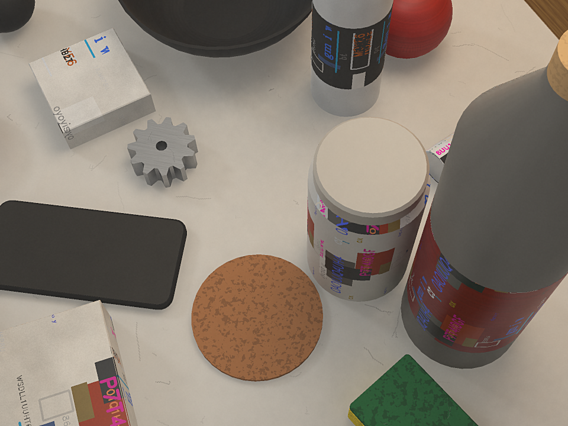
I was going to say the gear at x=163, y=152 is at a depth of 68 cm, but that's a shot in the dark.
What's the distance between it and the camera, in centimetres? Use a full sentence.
The distance from the camera to the gear at x=163, y=152 is 64.6 cm.
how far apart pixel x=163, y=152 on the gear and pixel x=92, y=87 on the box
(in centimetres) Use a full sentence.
The vector from pixel x=163, y=152 on the gear to pixel x=92, y=87 on the box has a length of 8.6 cm.
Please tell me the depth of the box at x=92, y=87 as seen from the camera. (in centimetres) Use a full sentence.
Seen from the camera, the box at x=92, y=87 lies at a depth of 66.7 cm.
